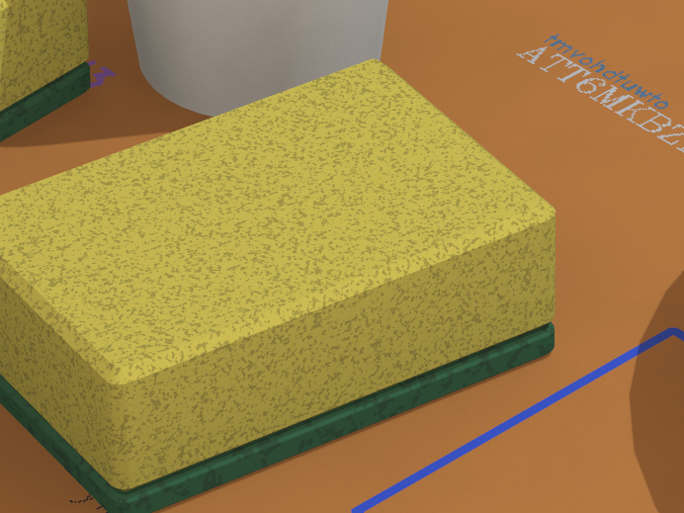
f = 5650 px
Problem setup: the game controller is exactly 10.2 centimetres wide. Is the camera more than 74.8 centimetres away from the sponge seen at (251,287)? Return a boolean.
True

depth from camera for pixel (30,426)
That's 101.1 centimetres.

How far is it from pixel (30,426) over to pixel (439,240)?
Roughly 8.1 centimetres.

